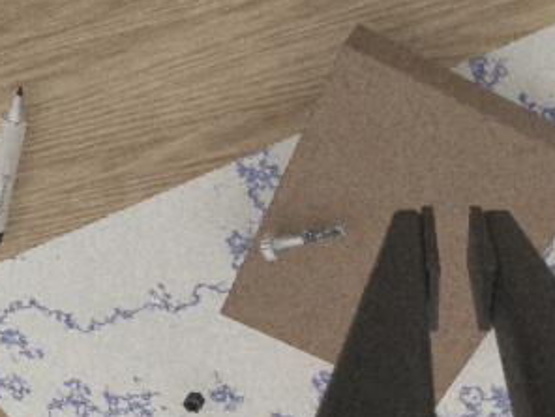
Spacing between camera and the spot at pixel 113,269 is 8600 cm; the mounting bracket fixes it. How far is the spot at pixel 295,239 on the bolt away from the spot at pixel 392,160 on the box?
roughly 4.9 cm
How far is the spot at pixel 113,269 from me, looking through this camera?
About 32.8 cm, going by the photo. Is 8600 cm a typo?
